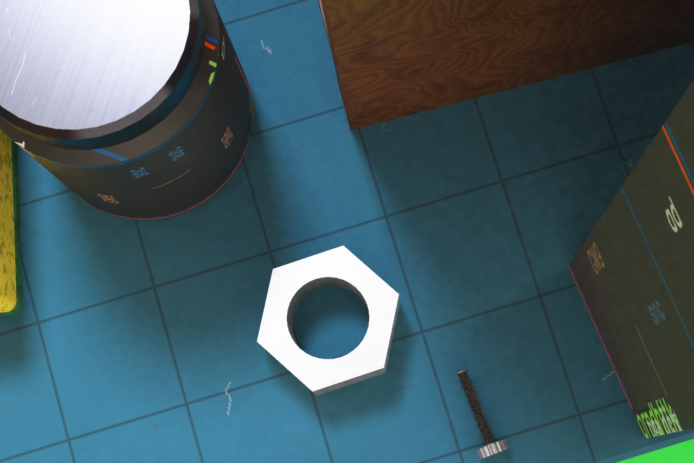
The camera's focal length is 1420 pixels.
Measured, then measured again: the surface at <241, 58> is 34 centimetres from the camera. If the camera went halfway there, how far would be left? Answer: 17 centimetres
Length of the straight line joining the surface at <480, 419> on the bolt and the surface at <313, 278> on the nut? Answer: 4.9 centimetres
